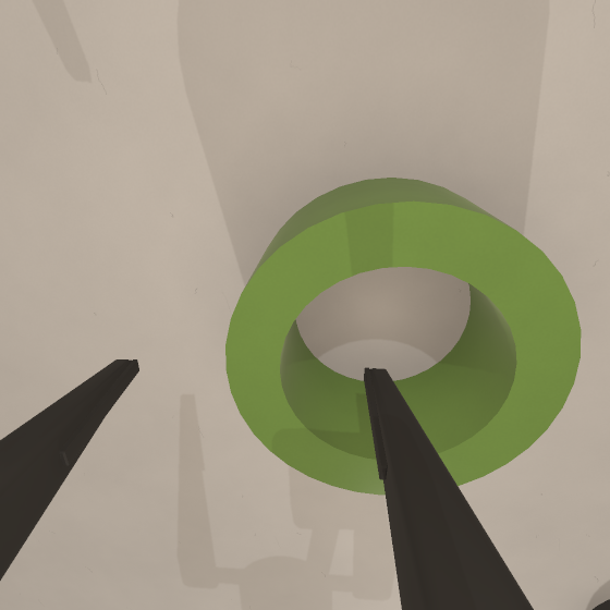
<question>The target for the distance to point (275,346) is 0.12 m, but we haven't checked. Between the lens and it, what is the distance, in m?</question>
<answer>0.127 m.</answer>
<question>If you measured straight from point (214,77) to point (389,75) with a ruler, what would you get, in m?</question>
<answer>0.061 m.</answer>
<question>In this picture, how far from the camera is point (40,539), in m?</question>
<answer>0.265 m.</answer>
